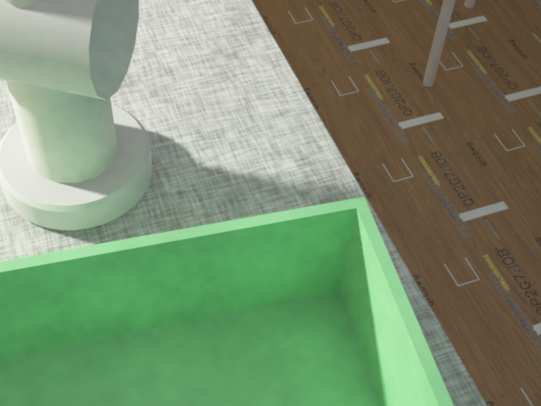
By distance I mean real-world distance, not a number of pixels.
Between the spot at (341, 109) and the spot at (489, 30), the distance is 553 millimeters.
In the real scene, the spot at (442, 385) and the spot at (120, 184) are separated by 348 millimeters, point to point.
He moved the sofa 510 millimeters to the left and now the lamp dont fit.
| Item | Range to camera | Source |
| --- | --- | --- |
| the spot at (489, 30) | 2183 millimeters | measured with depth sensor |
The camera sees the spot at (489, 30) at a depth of 2183 millimeters.
